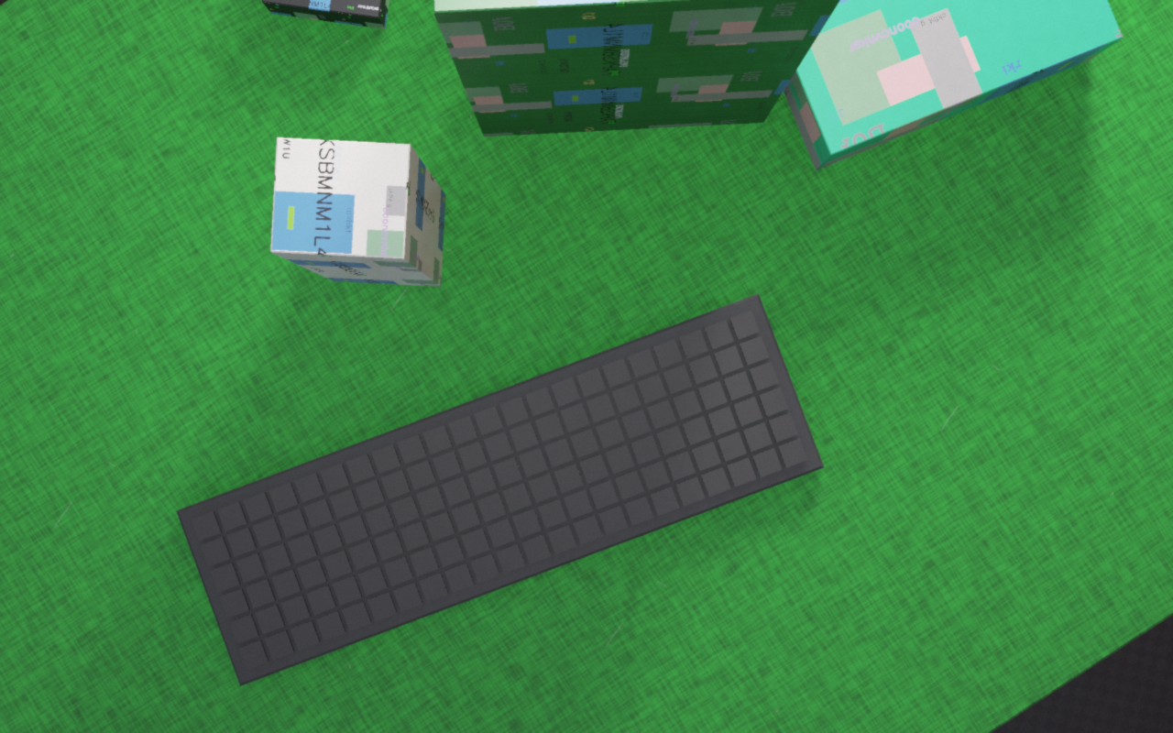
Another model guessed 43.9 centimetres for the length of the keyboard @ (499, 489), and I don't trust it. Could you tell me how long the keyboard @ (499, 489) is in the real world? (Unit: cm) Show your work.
Distance from the camera ~ 94.7 cm
Edge pixels: (208, 598), (791, 380)
Size in pixels = sqrt((791 - 208)**2 + (598 - 380)**2) = 622 px
Focal length ~ 1360 px
Real size = distance from the camera * size in pixels / focal length = 94.7 * 622 / 1360 = 43.3 cm
